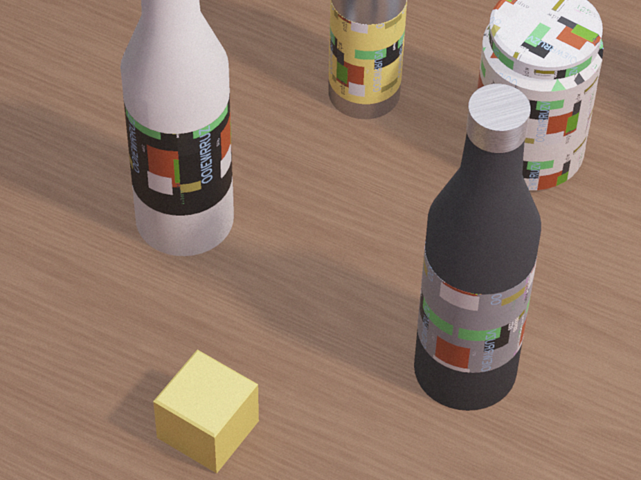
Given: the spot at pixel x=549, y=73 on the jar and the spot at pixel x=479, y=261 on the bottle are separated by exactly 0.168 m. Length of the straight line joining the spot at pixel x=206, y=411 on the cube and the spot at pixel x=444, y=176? 0.247 m.
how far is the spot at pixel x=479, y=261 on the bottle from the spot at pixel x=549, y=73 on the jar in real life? 0.168 m.
